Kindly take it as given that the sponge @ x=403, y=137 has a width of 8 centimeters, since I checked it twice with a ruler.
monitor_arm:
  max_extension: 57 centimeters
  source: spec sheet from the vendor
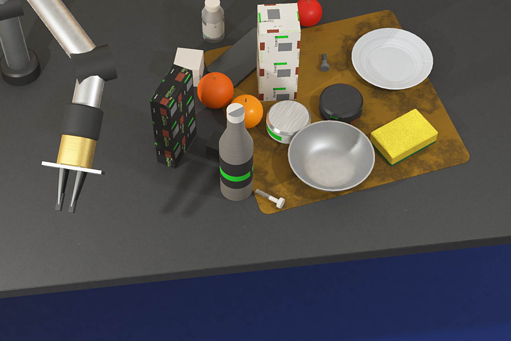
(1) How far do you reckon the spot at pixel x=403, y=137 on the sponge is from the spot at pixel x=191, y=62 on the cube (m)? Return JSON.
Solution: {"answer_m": 0.46}
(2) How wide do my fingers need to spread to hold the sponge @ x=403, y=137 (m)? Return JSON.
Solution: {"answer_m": 0.08}
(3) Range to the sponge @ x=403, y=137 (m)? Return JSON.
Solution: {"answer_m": 2}
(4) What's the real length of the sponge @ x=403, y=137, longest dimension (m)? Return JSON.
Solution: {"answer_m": 0.12}
